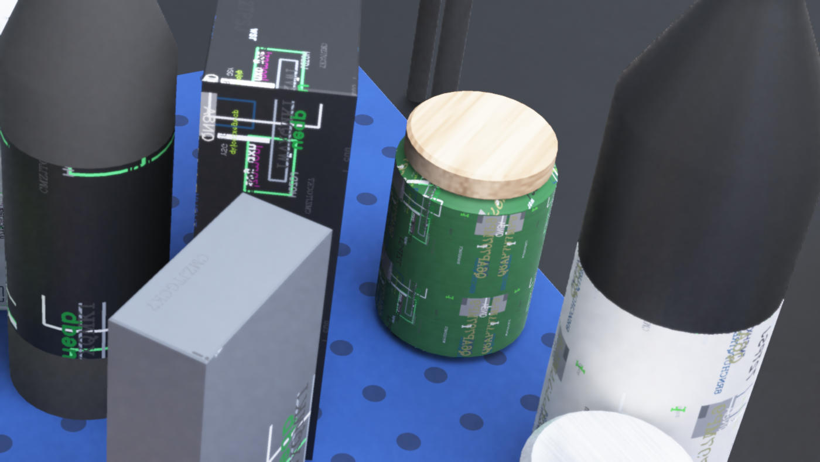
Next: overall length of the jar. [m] It's 0.136 m long.
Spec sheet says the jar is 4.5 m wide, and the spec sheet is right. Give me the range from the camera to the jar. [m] About 0.782 m from the camera.
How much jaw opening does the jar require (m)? Roughly 0.08 m. The 4.5 m figure must have the wrong number or unit.
